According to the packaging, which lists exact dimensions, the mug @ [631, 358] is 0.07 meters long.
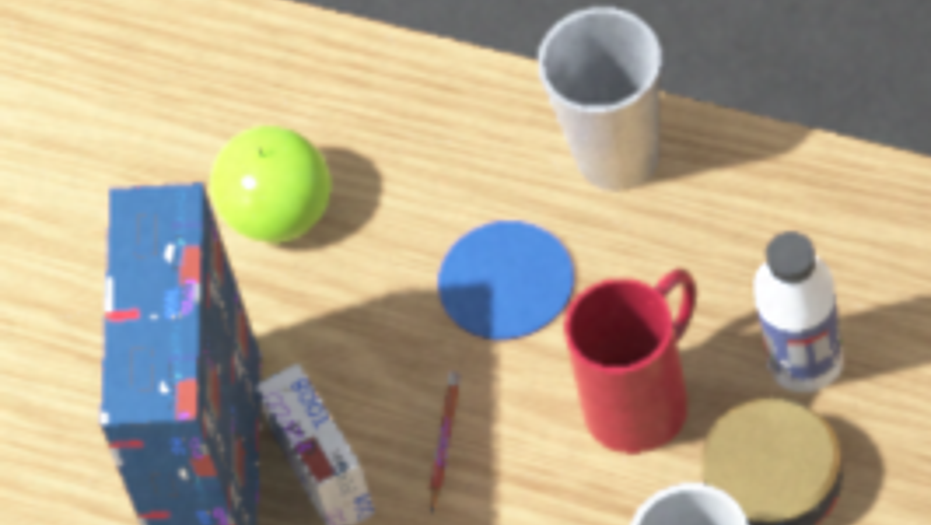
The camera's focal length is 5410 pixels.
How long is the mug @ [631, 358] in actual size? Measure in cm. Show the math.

True size = 7.0 cm (as stated)
So the length is 7.0 cm.
